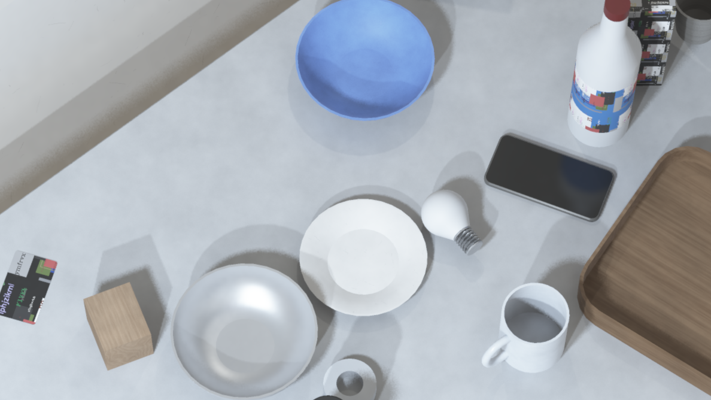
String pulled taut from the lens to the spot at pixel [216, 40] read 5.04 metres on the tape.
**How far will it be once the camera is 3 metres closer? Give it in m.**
2.04

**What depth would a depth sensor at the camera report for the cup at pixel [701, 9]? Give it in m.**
4.74

